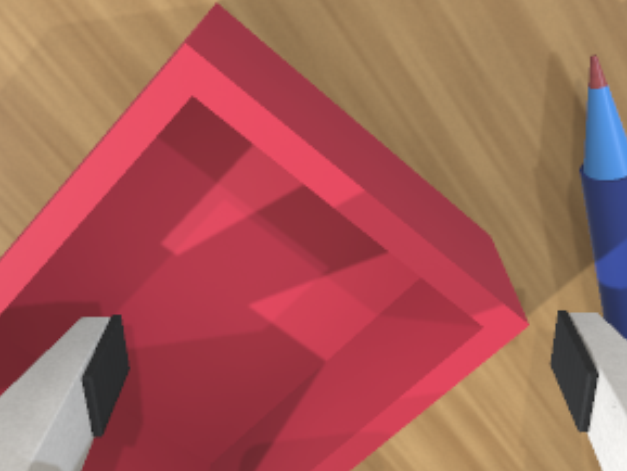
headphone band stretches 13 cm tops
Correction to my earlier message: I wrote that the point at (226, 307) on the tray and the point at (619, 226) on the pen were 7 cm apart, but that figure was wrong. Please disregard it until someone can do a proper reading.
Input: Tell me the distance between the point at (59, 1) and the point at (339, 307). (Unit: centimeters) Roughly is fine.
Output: 8 cm
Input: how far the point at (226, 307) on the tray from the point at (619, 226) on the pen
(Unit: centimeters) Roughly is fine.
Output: 8 cm
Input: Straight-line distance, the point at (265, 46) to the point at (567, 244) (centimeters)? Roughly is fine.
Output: 7 cm
